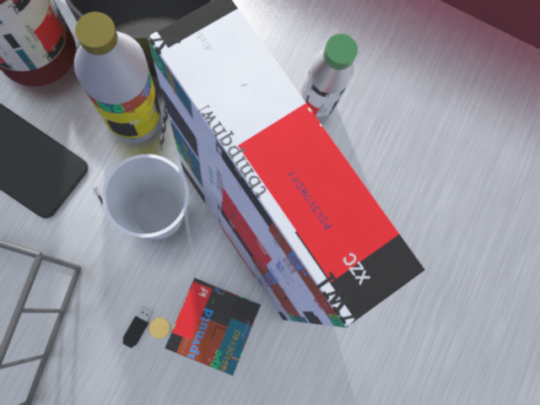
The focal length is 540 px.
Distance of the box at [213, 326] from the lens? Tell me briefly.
The box at [213, 326] sits about 49.3 cm away.
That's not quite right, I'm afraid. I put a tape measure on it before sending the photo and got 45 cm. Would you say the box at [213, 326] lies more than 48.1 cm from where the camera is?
no
